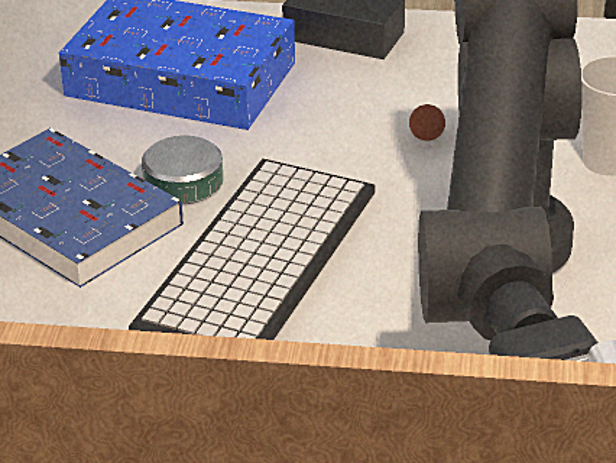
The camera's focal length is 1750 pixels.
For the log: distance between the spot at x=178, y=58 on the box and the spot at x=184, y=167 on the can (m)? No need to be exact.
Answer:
Approx. 0.18 m.
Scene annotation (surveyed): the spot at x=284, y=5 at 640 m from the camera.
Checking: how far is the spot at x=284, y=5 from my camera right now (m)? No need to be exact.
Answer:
I think there's been a mix-up: it looks like 2.06 m, not 640 m.
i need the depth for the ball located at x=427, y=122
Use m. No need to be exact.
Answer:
Approx. 1.88 m.
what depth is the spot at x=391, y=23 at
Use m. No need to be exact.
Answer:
Approx. 2.04 m.
